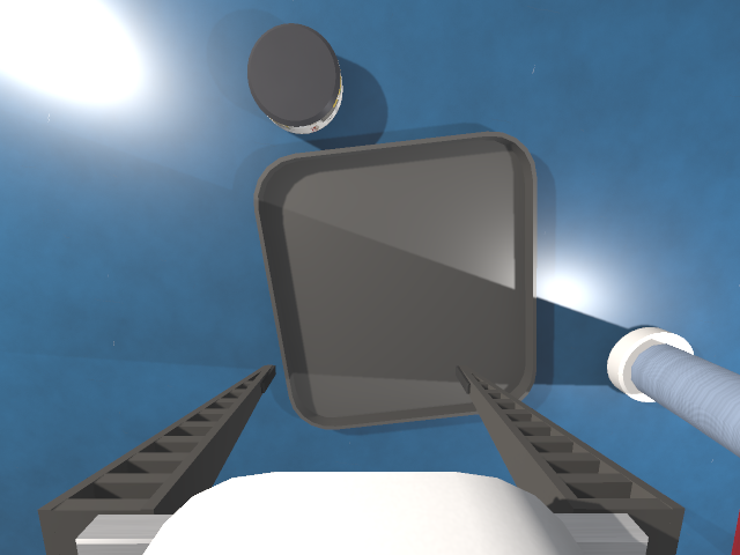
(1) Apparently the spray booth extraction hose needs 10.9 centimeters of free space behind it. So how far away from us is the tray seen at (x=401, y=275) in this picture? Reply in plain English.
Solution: The depth is 34.8 centimeters.
